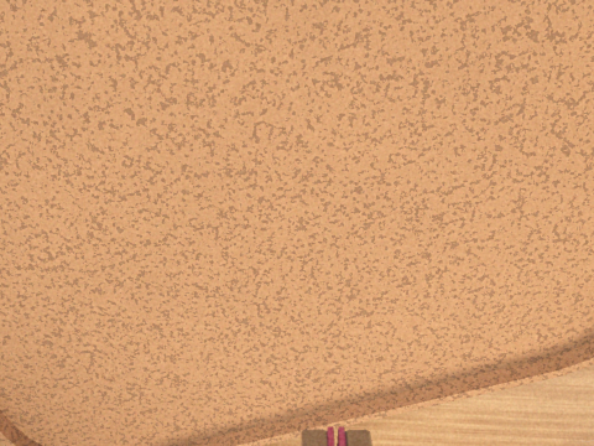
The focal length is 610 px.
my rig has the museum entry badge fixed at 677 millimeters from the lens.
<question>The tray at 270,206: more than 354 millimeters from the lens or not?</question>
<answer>No</answer>
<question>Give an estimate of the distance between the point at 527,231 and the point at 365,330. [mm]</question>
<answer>79</answer>
